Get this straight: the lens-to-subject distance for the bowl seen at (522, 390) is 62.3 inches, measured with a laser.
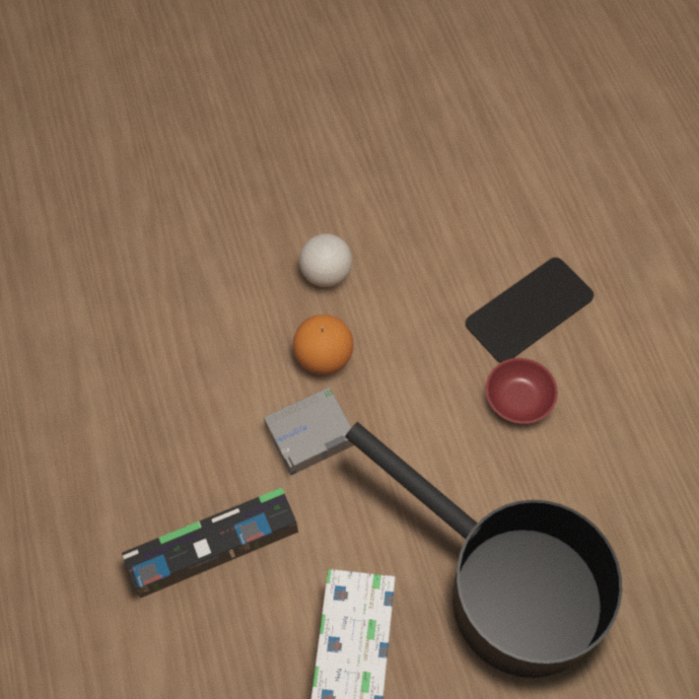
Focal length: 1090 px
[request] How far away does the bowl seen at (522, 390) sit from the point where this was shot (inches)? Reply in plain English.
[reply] 62.3 inches from the camera.
